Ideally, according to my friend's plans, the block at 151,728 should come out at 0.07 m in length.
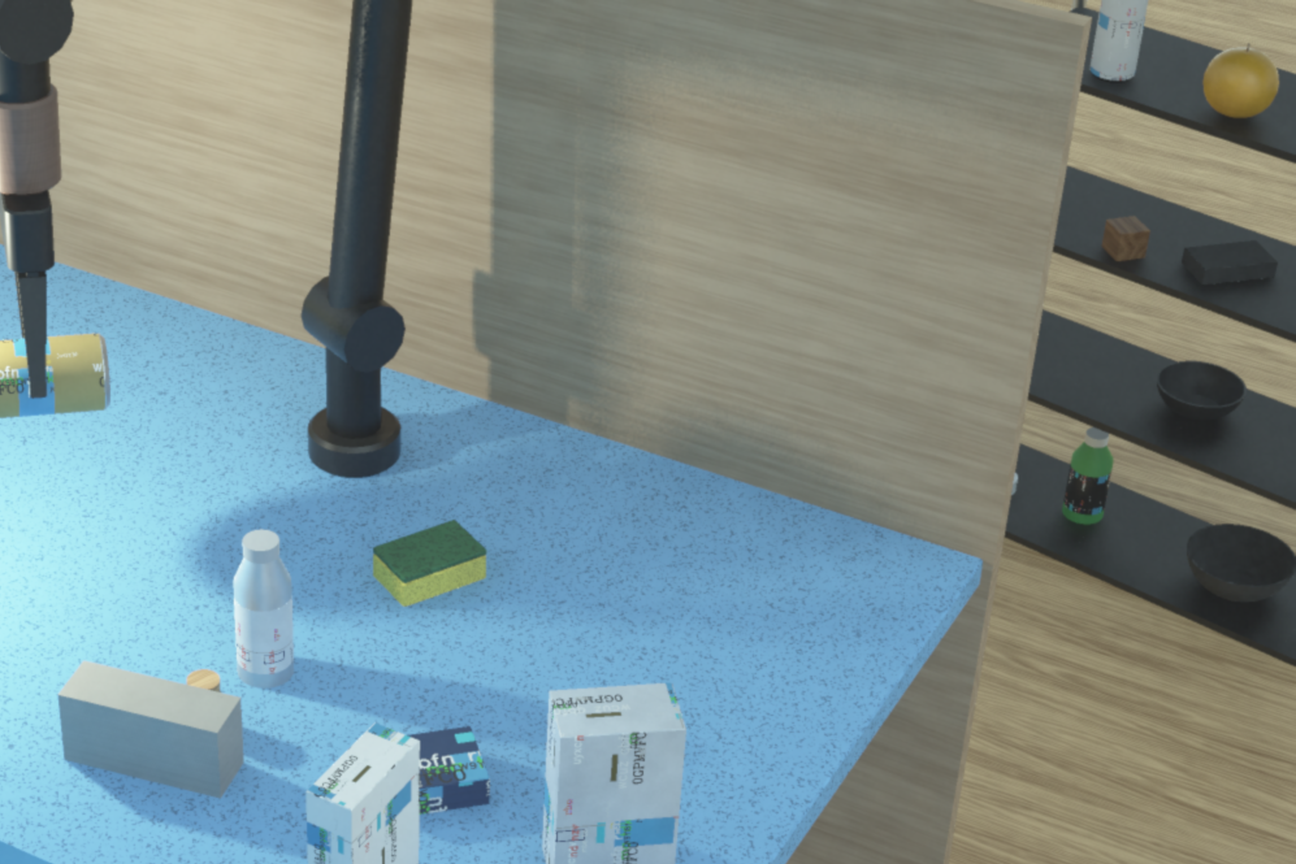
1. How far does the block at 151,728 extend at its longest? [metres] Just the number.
0.15
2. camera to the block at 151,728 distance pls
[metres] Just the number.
2.01
